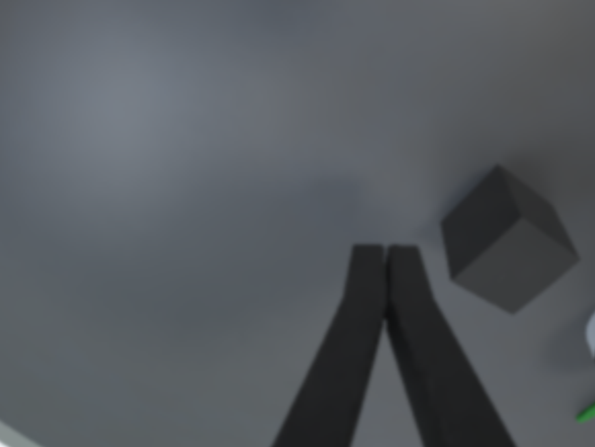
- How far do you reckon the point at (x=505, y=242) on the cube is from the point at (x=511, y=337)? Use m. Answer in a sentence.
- The distance from the point at (x=505, y=242) on the cube to the point at (x=511, y=337) is 0.098 m.
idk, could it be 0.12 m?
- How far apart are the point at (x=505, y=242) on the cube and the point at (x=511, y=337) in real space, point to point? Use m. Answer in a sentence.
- Measured in 3D, the distance from the point at (x=505, y=242) on the cube to the point at (x=511, y=337) is 0.098 m.
